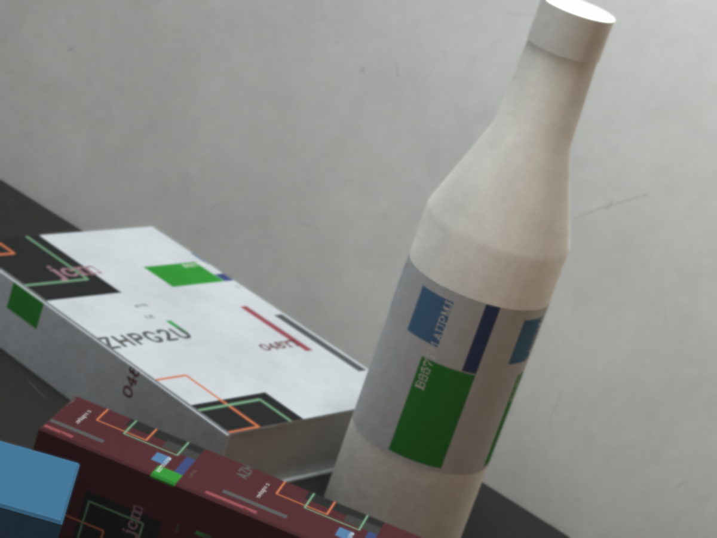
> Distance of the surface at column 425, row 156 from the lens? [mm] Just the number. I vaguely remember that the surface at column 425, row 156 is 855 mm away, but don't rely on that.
1191
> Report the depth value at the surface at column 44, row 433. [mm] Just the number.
751
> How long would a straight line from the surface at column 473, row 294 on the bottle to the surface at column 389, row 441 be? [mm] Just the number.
73
